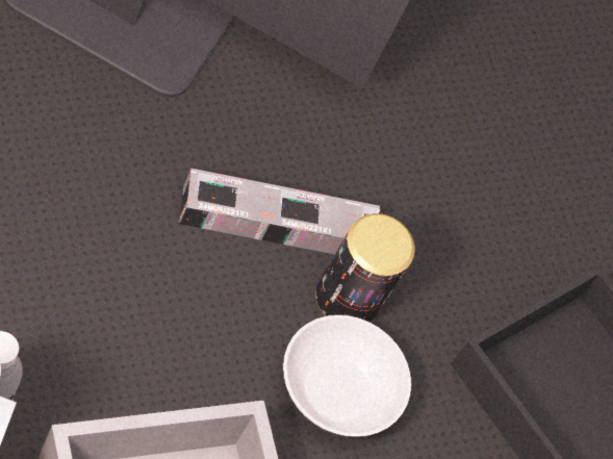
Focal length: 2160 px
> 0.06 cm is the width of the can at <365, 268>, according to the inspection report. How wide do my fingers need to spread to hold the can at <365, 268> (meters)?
I think there's been a mix-up: it looks like 0.06 m, not 0.06 cm.
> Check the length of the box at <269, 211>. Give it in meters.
0.17 m
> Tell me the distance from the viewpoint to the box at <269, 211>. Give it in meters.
2.13 m
